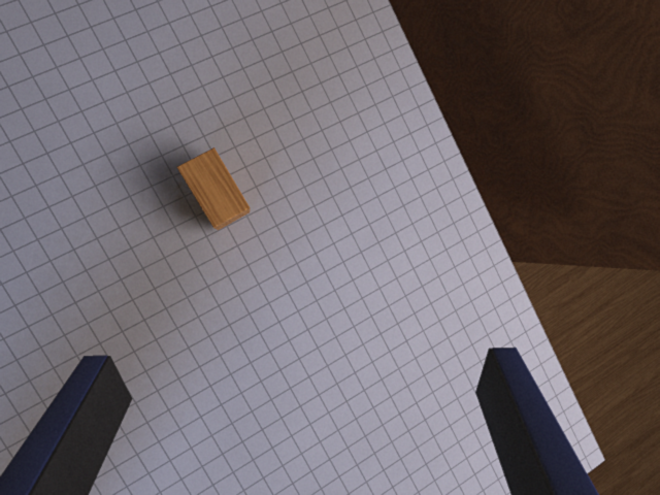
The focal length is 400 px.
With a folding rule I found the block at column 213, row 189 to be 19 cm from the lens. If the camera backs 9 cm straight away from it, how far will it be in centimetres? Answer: 28 cm.
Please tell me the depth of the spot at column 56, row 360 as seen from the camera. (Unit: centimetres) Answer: 20.5 cm.
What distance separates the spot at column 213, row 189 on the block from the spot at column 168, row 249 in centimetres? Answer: 5 cm.
